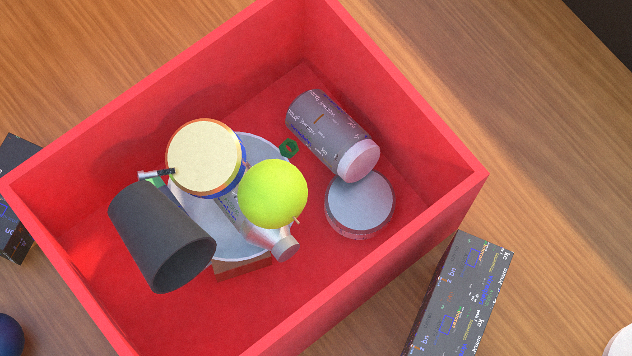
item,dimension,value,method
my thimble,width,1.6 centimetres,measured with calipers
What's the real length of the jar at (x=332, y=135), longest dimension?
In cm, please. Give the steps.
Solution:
Distance ~ 121.0 cm
Edge pixels: (294, 99), (370, 171)
Apparent size = sqrt((370 - 294)**2 + (171 - 99)**2) = 105 px
Focal length ~ 1020 px
Physical size = distance * apparent size / focal length = 121.0 * 105 / 1020 = 12.5 cm
